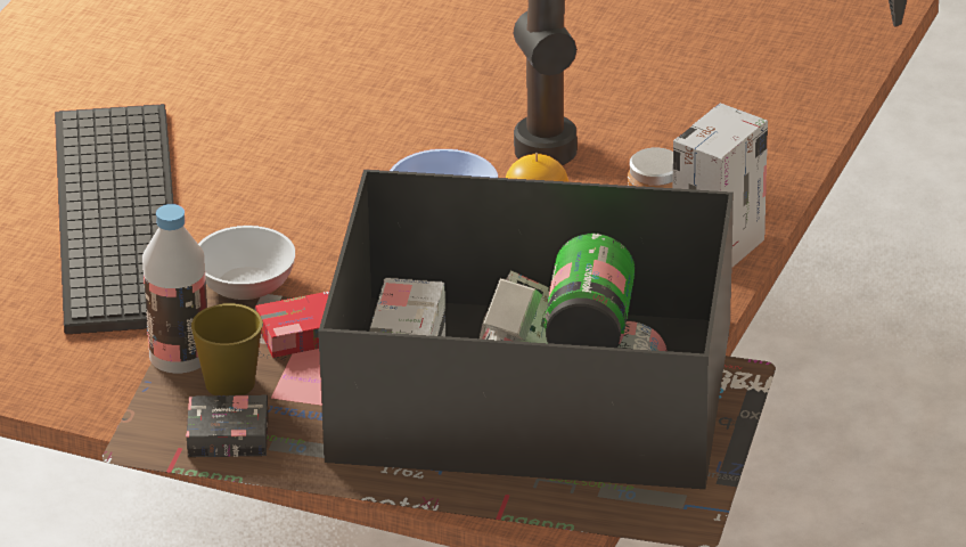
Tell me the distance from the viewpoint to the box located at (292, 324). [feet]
approximately 15.4 ft
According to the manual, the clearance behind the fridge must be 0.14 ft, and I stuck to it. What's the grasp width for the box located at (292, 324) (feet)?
approximately 0.2 ft
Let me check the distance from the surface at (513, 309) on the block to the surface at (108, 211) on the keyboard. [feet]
approximately 1.9 ft
